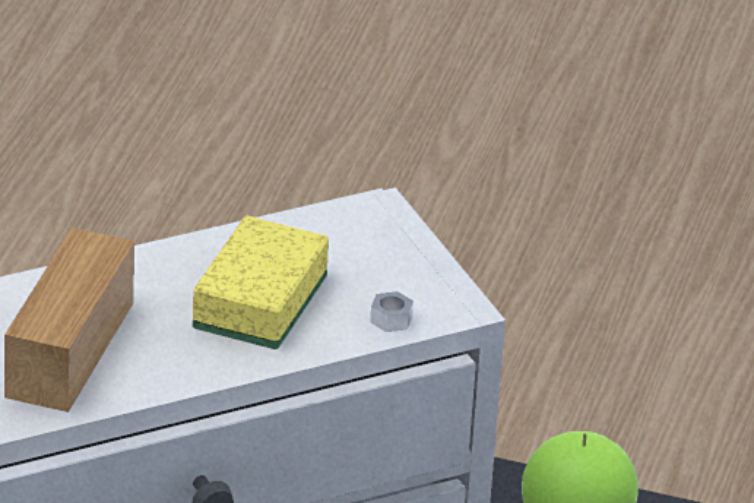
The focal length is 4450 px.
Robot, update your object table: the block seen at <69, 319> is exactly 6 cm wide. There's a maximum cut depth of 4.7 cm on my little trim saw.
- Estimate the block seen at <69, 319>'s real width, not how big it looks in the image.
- 6 cm, as you mentioned.
